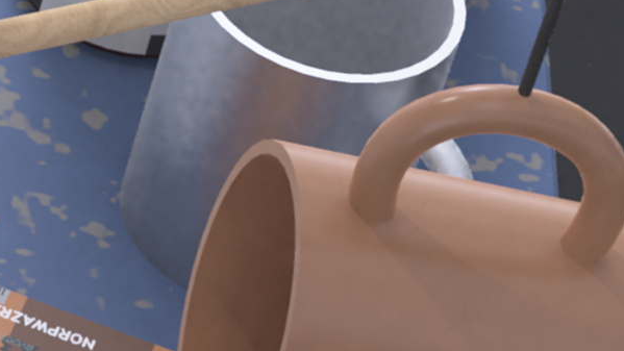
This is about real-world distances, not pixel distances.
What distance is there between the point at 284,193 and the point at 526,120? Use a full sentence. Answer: A string stretched from the point at 284,193 to the point at 526,120 would measure 7.8 cm.
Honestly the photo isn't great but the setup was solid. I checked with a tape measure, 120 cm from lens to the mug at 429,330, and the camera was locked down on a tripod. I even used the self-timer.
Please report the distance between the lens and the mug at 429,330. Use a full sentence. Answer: The camera is separated from the mug at 429,330 by 120 cm.
